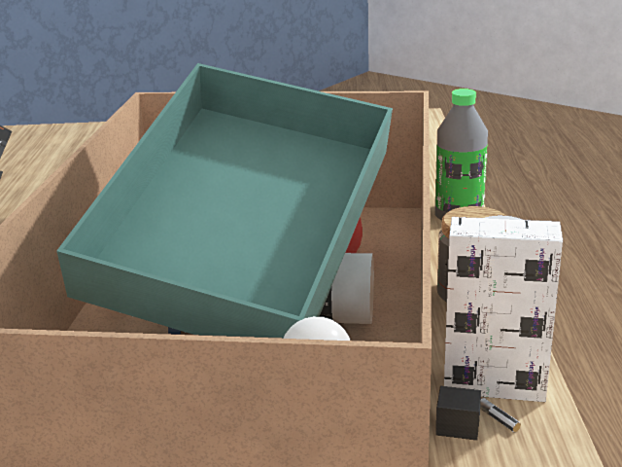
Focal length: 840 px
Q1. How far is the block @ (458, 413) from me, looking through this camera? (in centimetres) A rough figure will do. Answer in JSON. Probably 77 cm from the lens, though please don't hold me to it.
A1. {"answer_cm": 74}

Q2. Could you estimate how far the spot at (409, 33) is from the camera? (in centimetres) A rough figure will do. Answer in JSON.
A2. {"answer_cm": 465}

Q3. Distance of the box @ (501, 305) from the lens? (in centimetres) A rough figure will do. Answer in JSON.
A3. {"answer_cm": 75}

